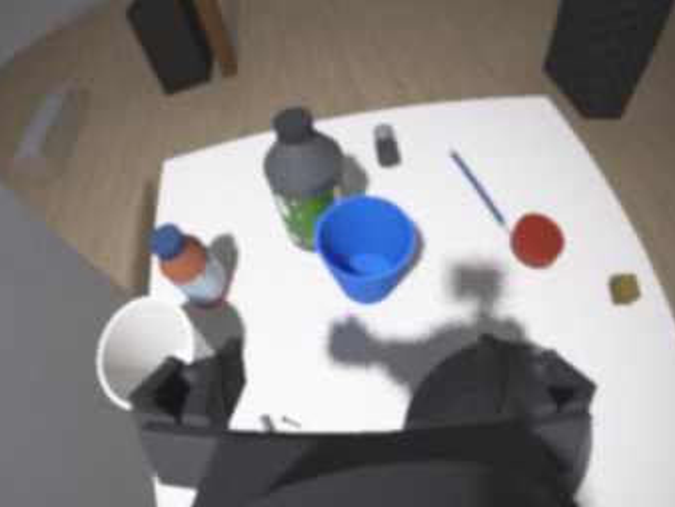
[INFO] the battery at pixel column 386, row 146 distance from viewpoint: 40.5 cm
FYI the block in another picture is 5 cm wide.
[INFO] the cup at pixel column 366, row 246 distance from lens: 35.6 cm
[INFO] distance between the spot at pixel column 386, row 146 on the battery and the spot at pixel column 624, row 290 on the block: 29.3 cm
